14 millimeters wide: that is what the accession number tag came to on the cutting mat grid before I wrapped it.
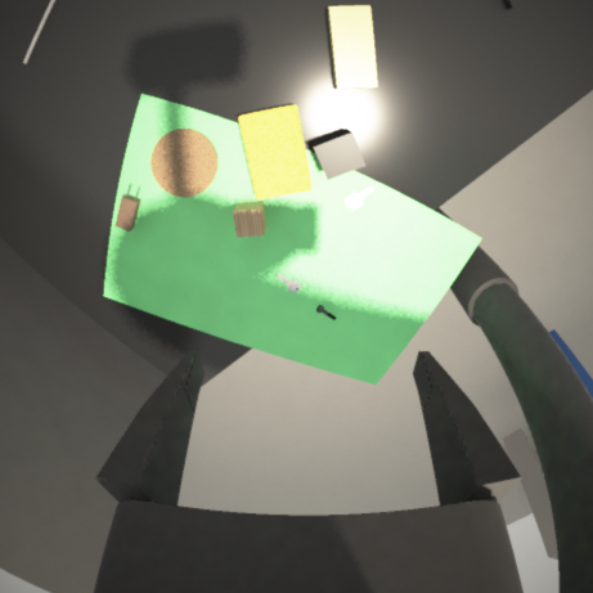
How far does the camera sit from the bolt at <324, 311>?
483 millimeters.
